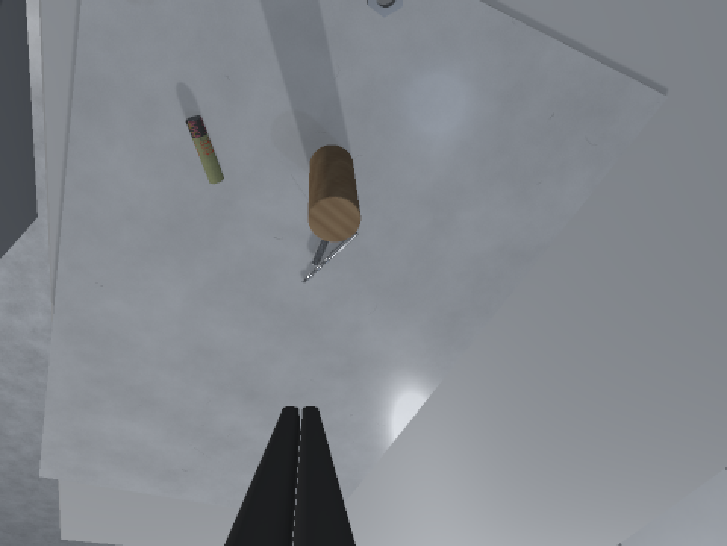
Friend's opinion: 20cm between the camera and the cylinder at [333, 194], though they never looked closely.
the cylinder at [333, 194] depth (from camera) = 26.8cm
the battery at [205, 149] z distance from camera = 31cm
